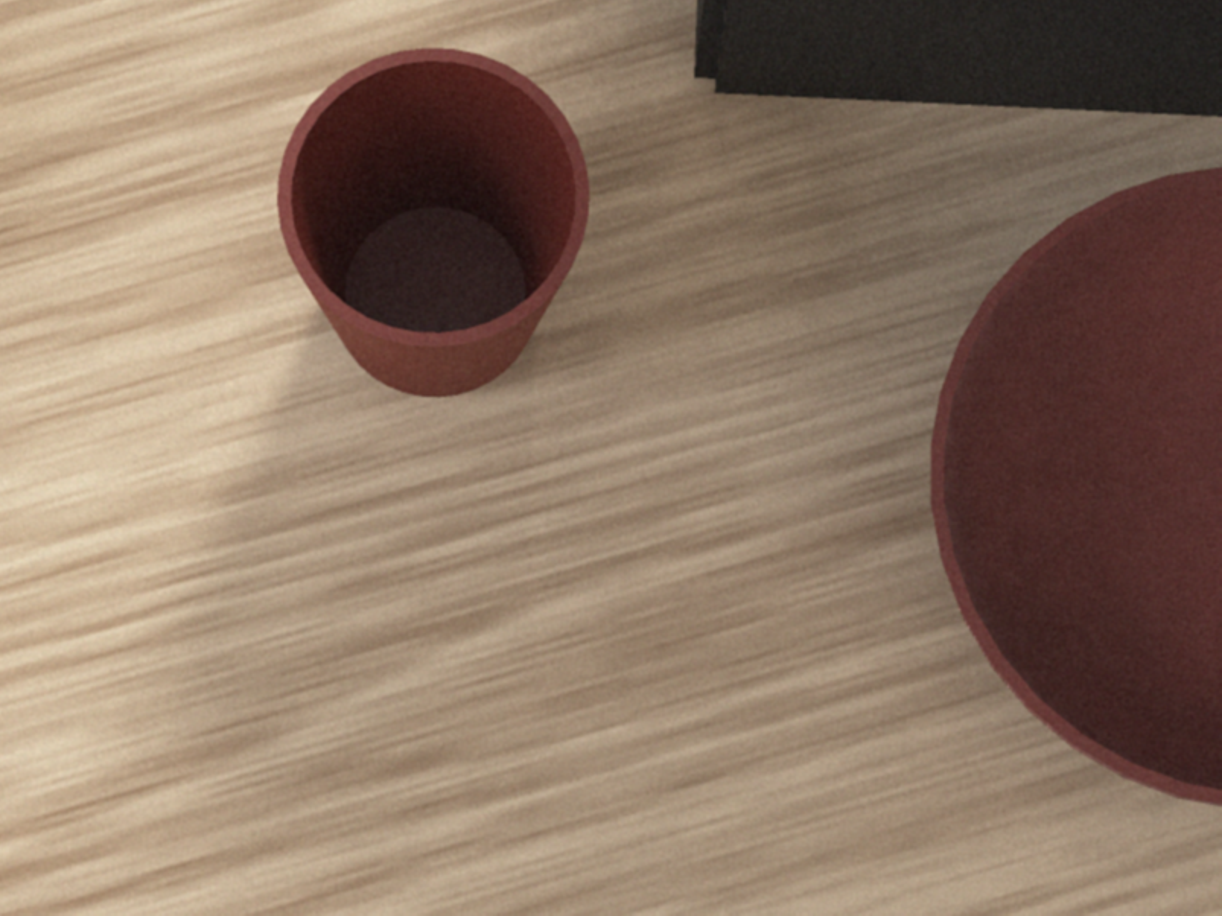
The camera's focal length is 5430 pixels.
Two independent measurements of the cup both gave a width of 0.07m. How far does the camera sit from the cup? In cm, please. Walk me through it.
True span ≈ 7.0 cm (given)
Endpoints: (292, 135), (557, 290)
Span in pixels = sqrt((557 - 292)^2 + (290 - 135)^2) = 307 px
Depth = focal length * true span / span in pixels = 5430 * 7.0 / 307 = 123.8 cm
